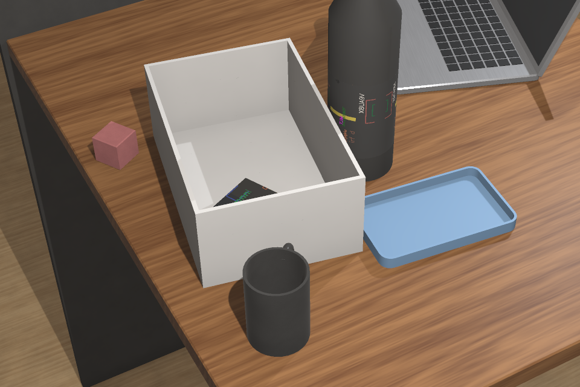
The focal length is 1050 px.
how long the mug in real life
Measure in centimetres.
12.1
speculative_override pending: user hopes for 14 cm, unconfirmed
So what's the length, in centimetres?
12.1
